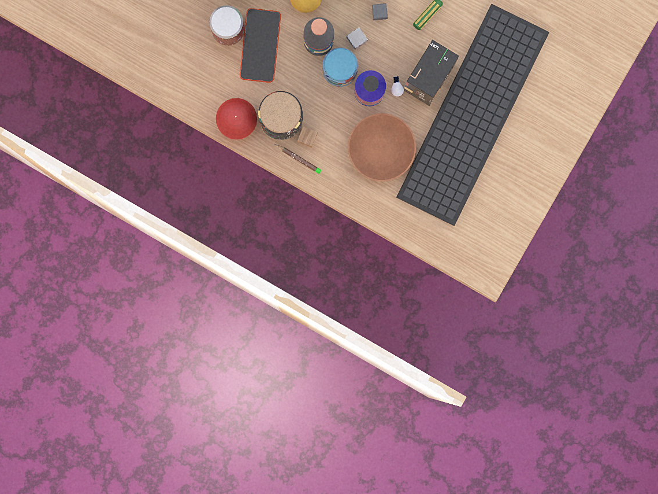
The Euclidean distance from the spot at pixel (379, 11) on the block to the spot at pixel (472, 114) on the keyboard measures 0.3 meters.
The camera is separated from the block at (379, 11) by 5.3 meters.
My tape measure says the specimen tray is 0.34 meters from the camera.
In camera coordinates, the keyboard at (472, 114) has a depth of 5.3 meters.
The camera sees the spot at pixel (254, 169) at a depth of 6 meters.
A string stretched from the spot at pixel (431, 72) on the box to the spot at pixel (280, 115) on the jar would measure 0.3 meters.
